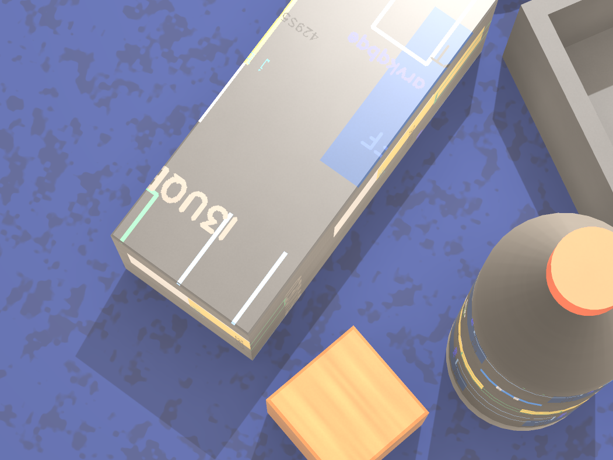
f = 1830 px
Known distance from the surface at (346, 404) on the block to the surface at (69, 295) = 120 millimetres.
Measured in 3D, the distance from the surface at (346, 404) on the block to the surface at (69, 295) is 120 millimetres.
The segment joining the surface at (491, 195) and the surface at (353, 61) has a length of 88 millimetres.
